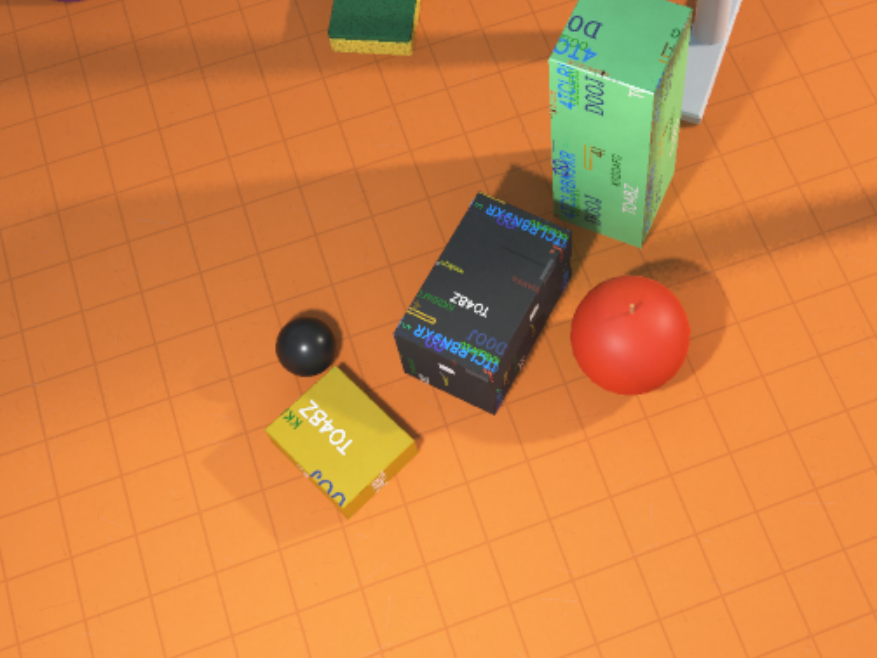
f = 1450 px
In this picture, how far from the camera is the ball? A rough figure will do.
100 centimetres
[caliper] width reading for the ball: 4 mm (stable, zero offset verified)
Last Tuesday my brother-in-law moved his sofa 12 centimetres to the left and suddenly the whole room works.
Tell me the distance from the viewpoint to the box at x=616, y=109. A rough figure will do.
92 centimetres
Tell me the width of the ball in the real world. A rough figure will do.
It looks closer to 4 centimetres, so I'd double-check that 4 mm.
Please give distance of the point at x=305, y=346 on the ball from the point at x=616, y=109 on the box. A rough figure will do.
27 centimetres
